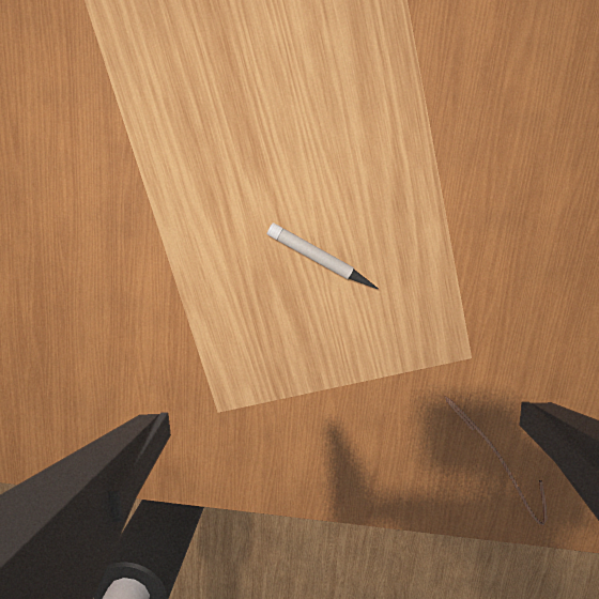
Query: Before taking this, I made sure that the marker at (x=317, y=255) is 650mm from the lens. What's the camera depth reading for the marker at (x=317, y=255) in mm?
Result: 650
